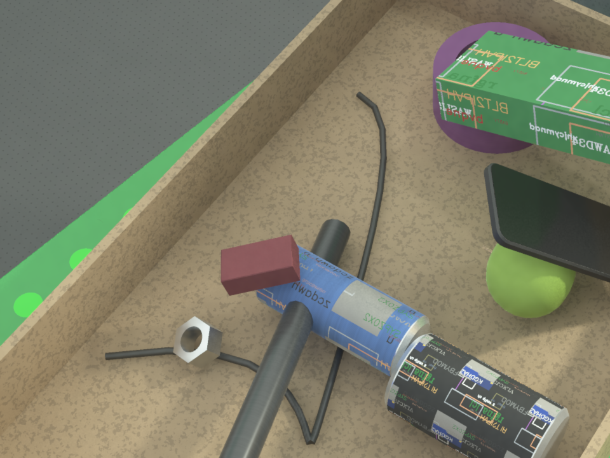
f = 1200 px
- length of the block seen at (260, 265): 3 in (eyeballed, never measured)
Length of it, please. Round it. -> Around 2 in
